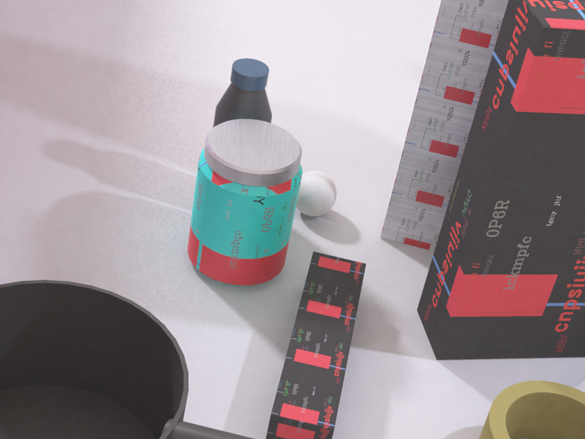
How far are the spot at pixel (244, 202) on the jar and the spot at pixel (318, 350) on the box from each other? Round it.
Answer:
0.13 meters
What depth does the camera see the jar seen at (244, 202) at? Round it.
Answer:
0.84 meters
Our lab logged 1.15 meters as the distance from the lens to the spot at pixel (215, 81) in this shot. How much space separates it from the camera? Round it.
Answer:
1.15 meters
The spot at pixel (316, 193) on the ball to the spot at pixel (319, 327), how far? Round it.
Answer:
0.18 meters
